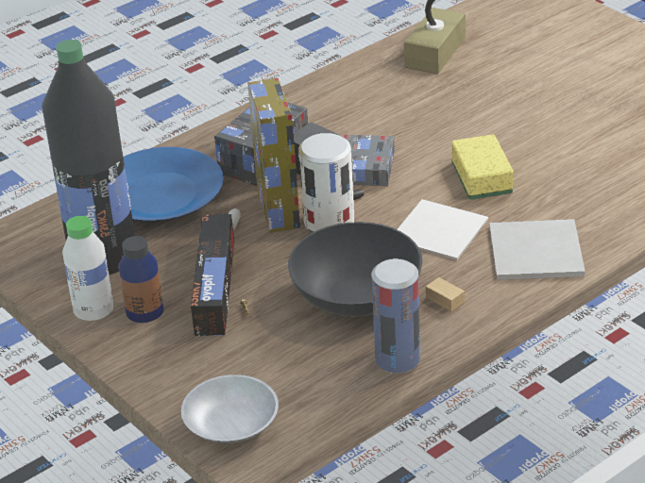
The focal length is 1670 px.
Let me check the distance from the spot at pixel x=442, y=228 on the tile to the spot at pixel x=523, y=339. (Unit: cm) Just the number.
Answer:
21
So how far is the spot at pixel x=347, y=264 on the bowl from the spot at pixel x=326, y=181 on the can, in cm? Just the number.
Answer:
11
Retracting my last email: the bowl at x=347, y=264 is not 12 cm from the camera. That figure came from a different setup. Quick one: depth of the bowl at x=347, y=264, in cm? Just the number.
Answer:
211
